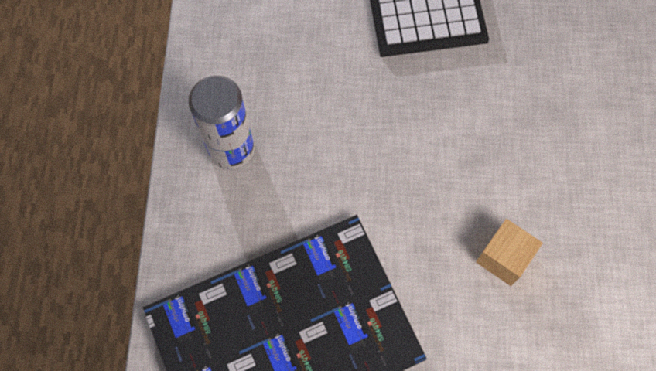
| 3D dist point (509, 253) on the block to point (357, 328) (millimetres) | 174 |
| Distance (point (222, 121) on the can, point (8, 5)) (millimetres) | 1457 |
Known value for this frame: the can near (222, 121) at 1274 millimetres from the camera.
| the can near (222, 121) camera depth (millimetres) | 1274 |
